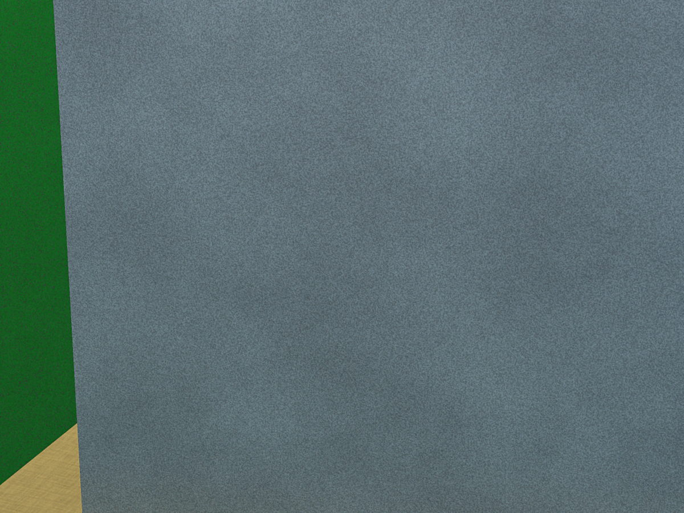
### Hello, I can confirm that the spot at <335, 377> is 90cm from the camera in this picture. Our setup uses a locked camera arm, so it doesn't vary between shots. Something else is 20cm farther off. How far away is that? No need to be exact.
110cm.

